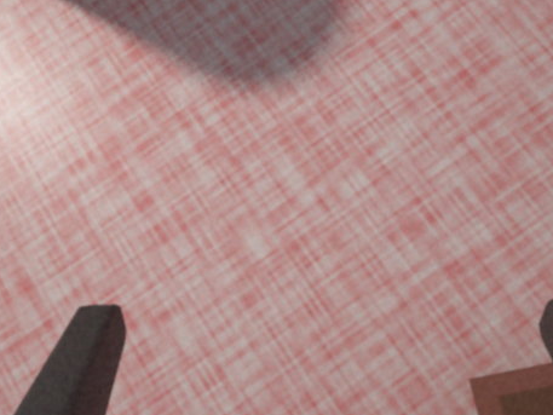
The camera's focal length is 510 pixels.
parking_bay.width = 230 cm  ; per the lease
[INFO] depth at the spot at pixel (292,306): 20 cm
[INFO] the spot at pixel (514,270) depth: 19 cm
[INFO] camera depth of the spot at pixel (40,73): 23 cm
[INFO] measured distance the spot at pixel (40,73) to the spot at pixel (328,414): 19 cm
